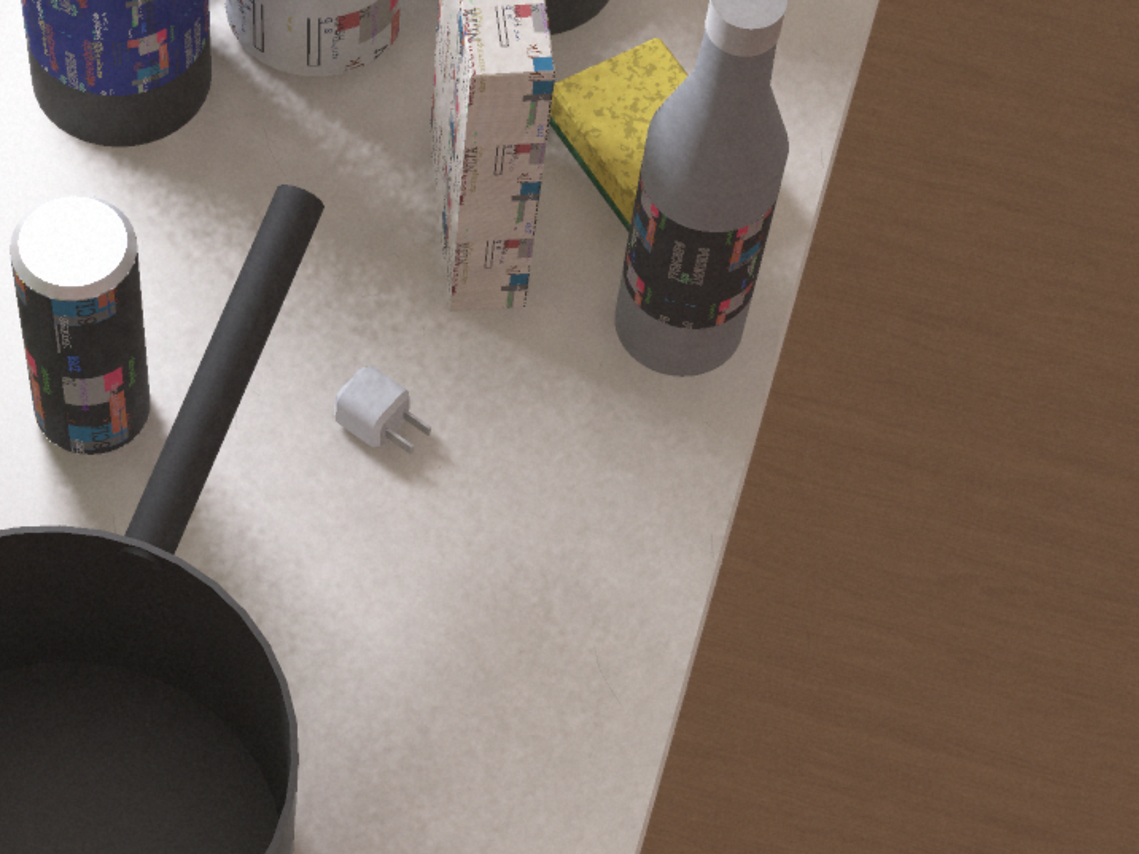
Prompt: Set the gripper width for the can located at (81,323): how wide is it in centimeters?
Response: 5.1 cm.

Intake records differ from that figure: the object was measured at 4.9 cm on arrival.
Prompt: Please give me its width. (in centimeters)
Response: 4.9 cm.

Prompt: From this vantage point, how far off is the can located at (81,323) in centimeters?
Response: 114.3 cm.

